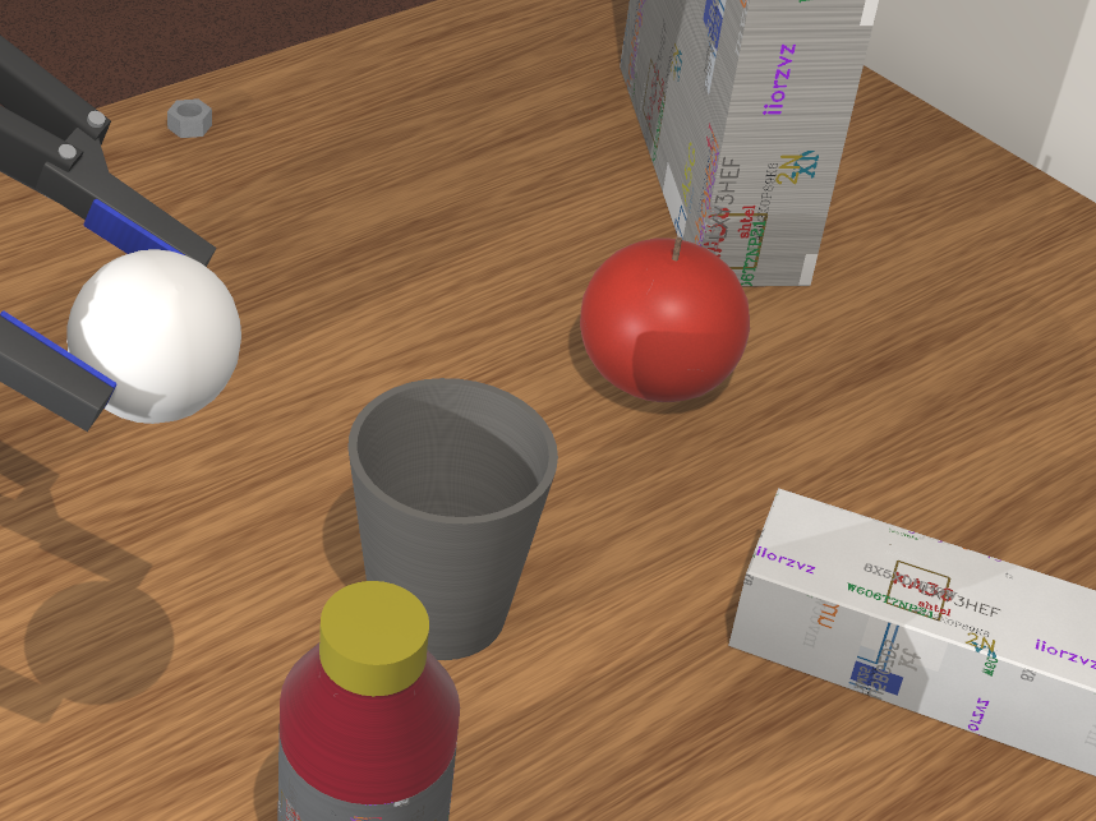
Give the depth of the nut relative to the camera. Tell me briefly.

The camera sees the nut at a depth of 88 centimetres.

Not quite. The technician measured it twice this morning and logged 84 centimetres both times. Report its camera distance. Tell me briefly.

Seen from the camera, the nut lies at a depth of 84 centimetres.

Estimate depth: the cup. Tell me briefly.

The distance between the lens and the cup is 61.3 centimetres.

